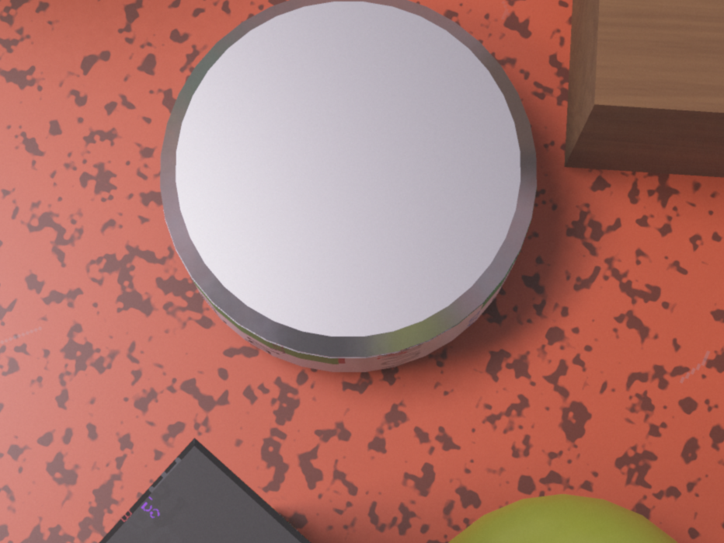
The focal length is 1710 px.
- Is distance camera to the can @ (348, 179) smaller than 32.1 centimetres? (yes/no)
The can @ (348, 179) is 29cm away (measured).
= yes
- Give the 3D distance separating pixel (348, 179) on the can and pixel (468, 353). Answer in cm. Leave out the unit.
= 4.3
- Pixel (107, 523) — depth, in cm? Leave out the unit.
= 30.6
